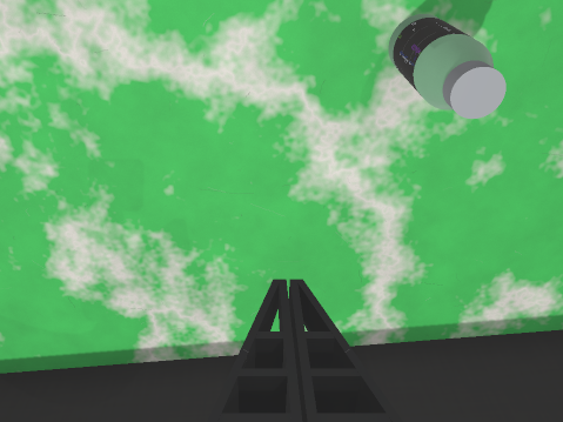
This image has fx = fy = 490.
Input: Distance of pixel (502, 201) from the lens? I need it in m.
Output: 0.455 meters
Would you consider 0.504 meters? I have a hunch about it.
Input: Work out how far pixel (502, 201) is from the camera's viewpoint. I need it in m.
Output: 0.455 meters
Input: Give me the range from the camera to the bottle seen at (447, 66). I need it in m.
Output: 0.291 meters
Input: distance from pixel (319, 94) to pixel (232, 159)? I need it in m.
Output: 0.091 meters
